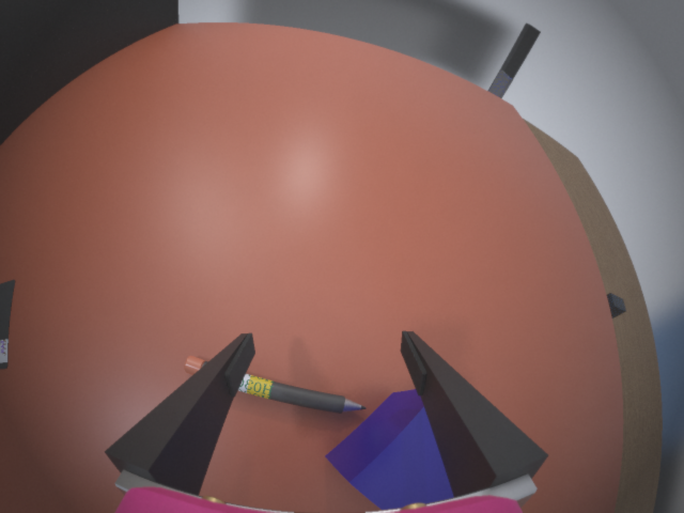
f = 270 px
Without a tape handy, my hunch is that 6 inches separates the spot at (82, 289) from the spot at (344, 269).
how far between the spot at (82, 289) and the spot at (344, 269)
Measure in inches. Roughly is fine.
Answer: 8
